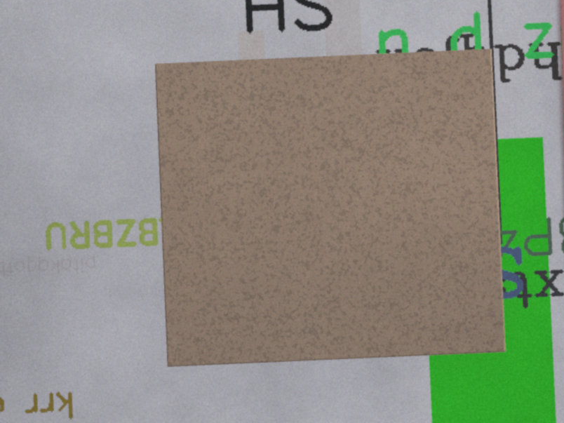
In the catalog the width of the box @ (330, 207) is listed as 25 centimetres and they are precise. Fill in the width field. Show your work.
Actual size ~ 25.0 cm (your figure)
So the width is 25.0 cm.
